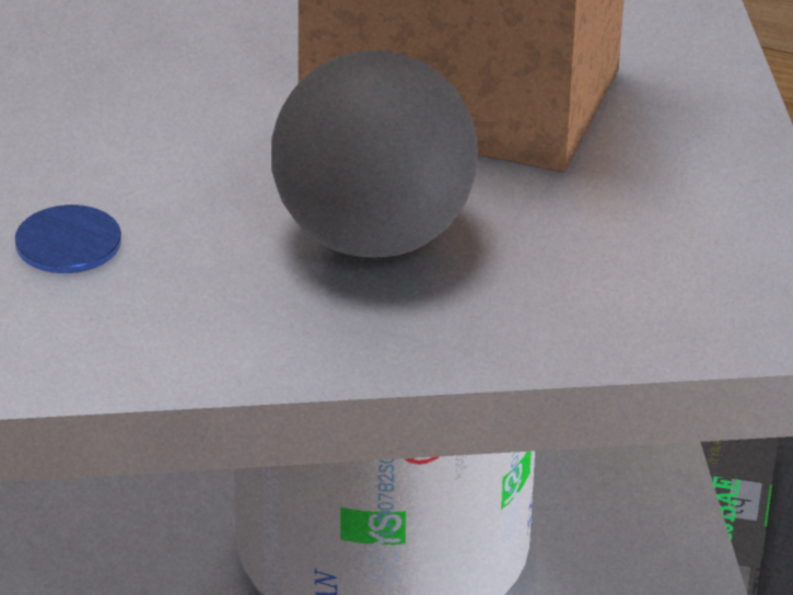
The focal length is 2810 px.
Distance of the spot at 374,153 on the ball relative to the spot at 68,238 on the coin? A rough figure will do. Roughly 7 cm in a straight line.
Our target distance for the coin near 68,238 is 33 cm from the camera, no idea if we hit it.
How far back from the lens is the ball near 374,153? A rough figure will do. The ball near 374,153 sits about 56 cm away.
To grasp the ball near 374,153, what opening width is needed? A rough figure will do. Around 4 cm across.
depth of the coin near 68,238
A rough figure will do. Roughly 59 cm from the viewpoint.
